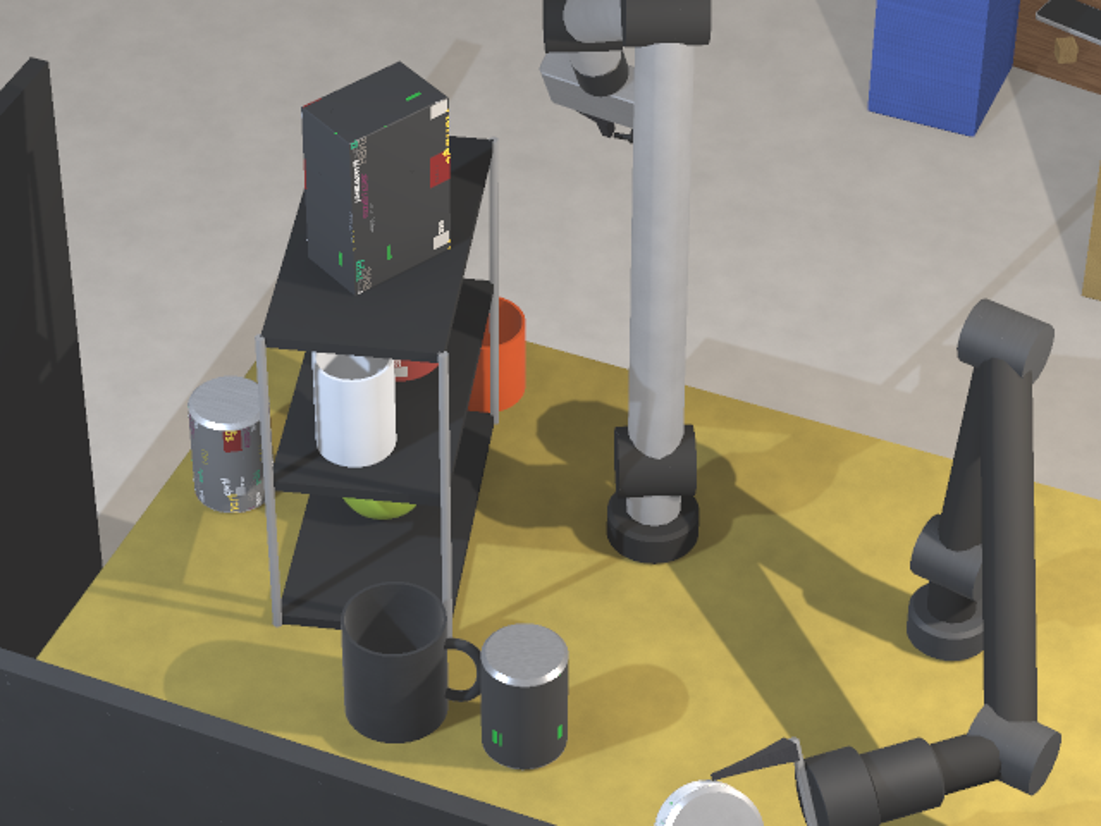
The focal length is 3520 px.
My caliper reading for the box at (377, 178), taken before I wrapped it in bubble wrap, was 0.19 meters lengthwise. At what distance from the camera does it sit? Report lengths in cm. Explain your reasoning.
Actual span = 19.0 cm (from the question)
Opposite edges: (373, 74), (383, 280)
Span in the image = √((383 - 373)² + (280 - 74)²) = 206 px
Depth = focal length · actual span / span in the image = 3520 · 19.0 / 206 = 324.7 cm
